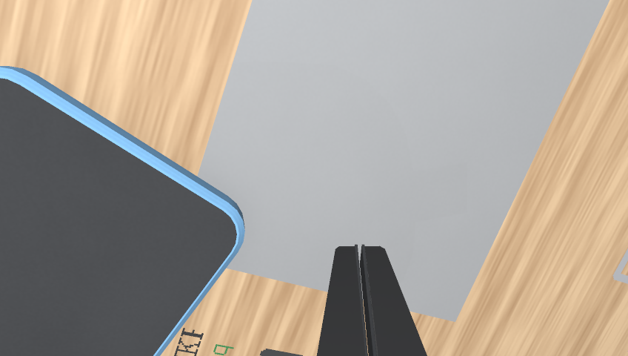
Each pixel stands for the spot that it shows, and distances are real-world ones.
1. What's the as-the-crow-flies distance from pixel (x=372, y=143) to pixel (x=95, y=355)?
9 cm
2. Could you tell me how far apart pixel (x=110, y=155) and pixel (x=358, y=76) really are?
6.3 cm
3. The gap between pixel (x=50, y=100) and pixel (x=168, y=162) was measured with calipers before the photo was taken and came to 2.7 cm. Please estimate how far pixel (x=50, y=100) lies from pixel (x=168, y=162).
2.7 cm
